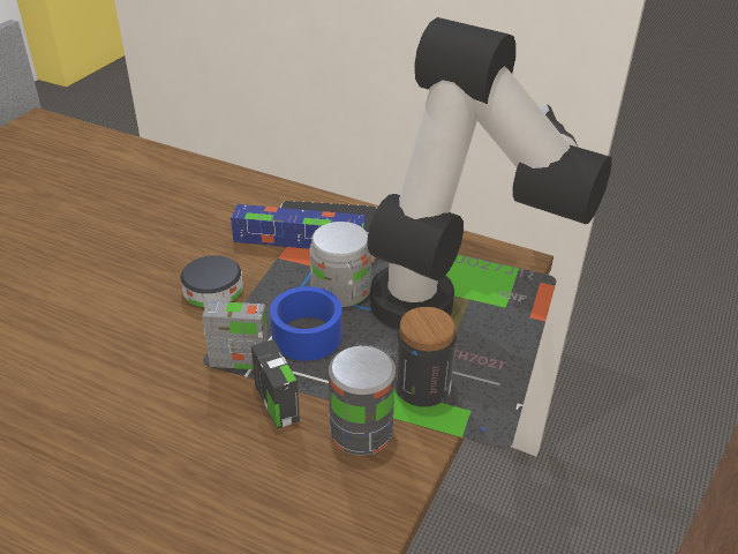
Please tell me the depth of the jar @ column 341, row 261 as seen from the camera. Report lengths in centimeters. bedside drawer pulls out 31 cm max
106 cm

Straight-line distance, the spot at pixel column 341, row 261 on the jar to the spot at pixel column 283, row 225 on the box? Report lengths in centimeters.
18 cm

